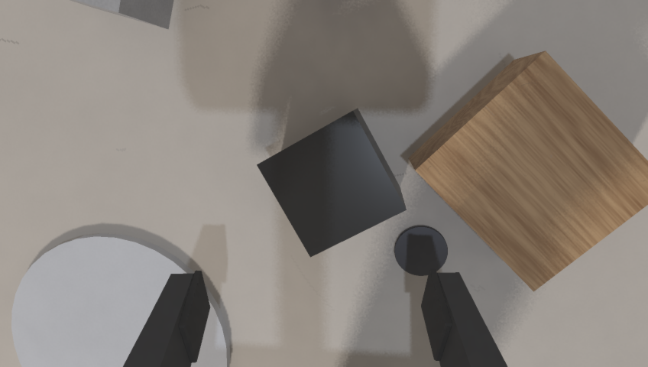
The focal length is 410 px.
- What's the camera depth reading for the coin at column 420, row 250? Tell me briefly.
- The z-distance from the camera to the coin at column 420, row 250 is 15.7 cm.
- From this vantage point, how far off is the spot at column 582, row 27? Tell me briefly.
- The distance between the lens and the spot at column 582, row 27 is 13.7 cm.
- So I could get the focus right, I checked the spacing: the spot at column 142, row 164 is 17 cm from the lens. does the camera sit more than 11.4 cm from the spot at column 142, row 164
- yes
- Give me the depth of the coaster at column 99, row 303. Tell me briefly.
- The camera is separated from the coaster at column 99, row 303 by 18.1 cm.
